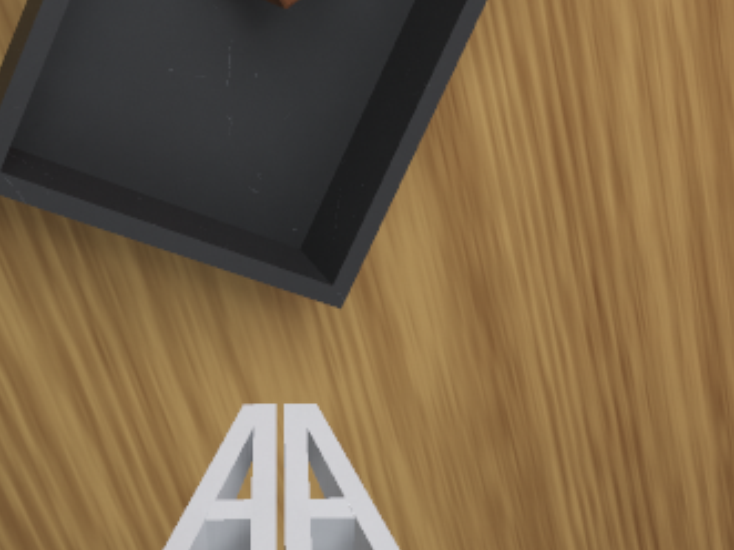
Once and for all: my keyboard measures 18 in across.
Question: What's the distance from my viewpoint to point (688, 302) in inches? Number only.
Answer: 19

